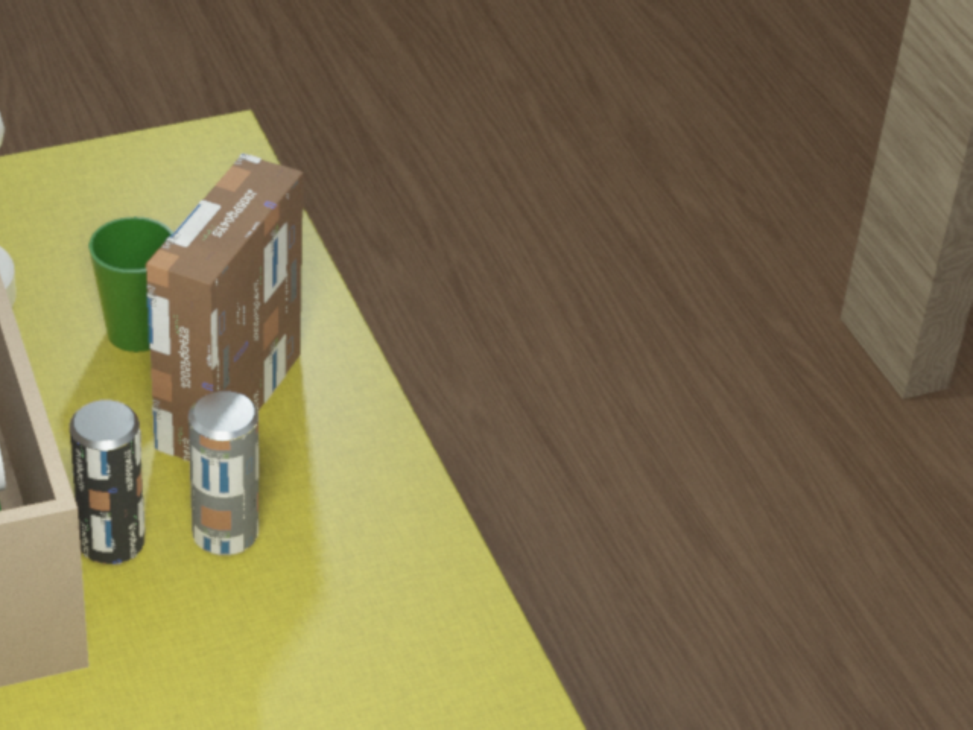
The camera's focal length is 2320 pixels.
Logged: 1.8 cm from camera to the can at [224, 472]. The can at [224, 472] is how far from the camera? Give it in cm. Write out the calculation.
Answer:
1.8 cm can't be right, so I'll go by the picture.
Actual span ≈ 5.1 cm
Endpoints: (190, 472), (257, 472)
Span in pixels = 257 - 190 = 67 px
Depth = focal length * actual span / span in pixels = 2320 * 5.1 / 67 = 176.6 cm
